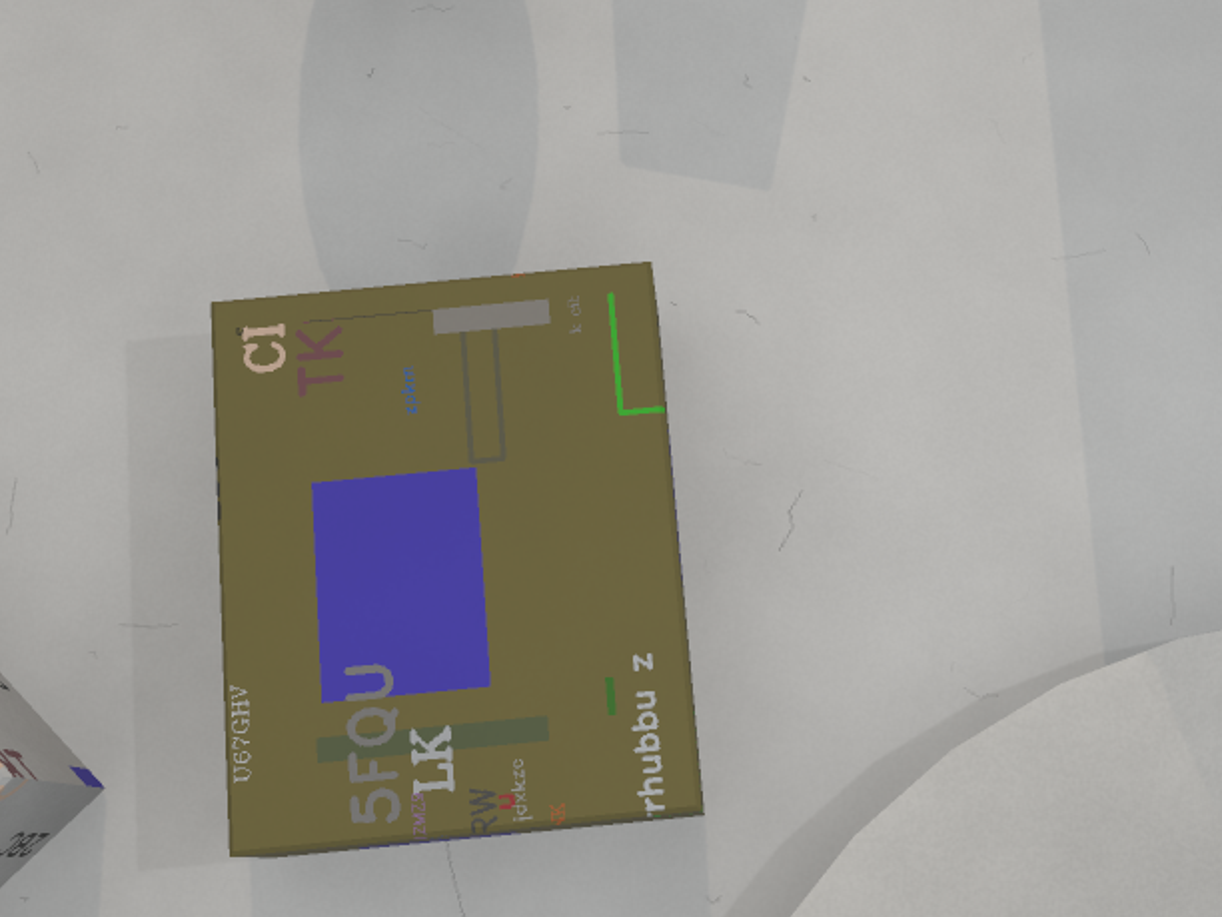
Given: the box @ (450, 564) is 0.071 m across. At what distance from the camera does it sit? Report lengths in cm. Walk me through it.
True size = 7.1 cm (from the question)
Endpoints: (221, 581), (678, 539)
Apparent size = √((678 - 221)² + (581 - 539)²) = 459 px
Focal length ≈ 1740 px
Distance = focal length × true size / apparent size = 1740 × 7.1 / 459 = 26.9 cm
